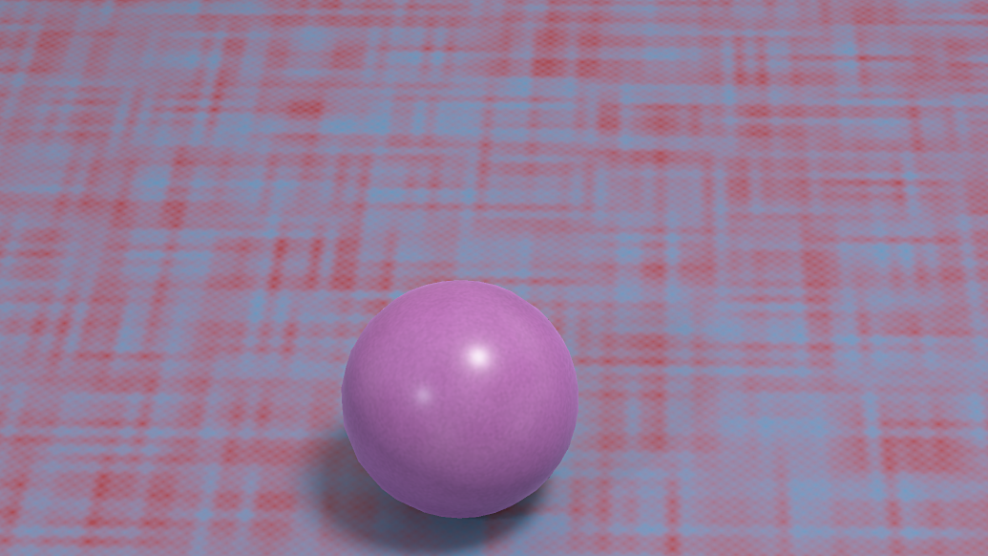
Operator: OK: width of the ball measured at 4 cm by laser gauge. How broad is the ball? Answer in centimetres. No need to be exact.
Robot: No need to estimate: it's 4 cm.
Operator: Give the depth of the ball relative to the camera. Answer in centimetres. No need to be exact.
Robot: 44 cm.
